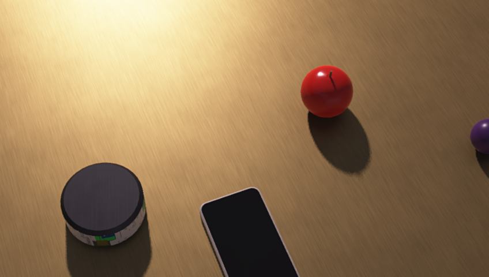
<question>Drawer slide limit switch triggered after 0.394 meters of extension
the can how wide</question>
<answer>0.083 meters</answer>
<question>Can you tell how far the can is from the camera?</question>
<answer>0.717 meters</answer>
